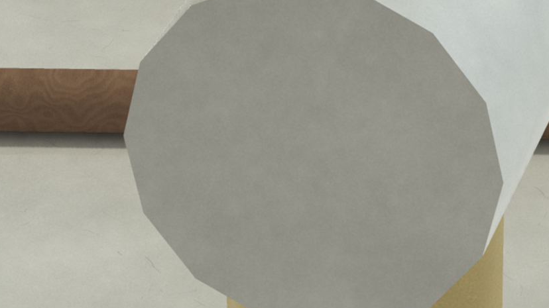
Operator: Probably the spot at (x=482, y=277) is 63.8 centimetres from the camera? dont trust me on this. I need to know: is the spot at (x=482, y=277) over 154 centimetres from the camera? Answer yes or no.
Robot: No.
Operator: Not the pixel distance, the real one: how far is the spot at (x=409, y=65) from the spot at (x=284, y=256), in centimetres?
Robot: I get 7.2 centimetres.
